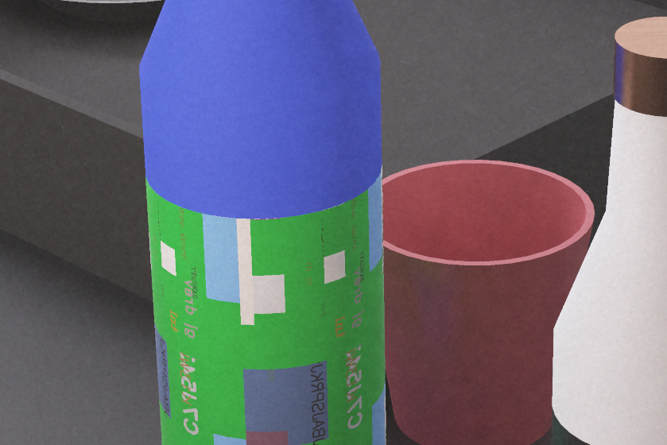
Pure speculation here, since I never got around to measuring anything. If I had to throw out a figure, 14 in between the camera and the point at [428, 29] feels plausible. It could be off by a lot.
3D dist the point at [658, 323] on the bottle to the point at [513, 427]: 9.2 in.
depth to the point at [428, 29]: 50.6 in.
